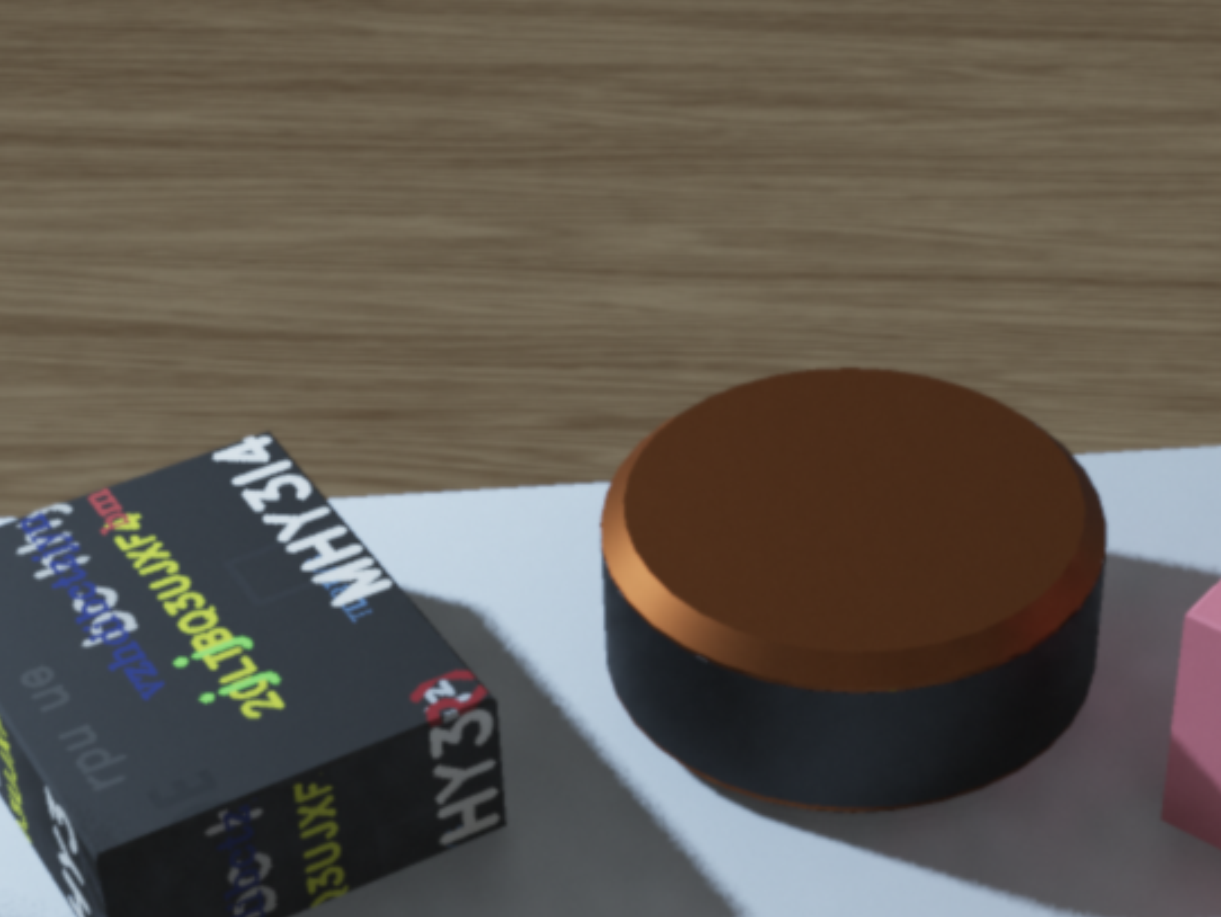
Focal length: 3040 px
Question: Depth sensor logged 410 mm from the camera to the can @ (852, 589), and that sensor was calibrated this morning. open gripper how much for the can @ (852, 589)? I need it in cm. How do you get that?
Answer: Depth ≈ 41.0 cm (given)
Edge pixels: (602, 590), (1102, 590)
Span in pixels = 1102 - 602 = 500 px
Physical span = depth × span in pixels / focal length = 41.0 × 500 / 3040 = 6.7 cm
